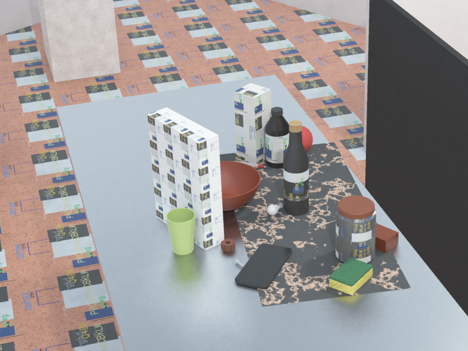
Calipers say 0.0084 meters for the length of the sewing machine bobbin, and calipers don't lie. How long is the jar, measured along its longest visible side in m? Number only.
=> 0.14
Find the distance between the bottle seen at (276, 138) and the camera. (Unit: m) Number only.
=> 2.59
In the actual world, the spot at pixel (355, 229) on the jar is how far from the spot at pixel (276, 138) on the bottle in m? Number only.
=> 0.49
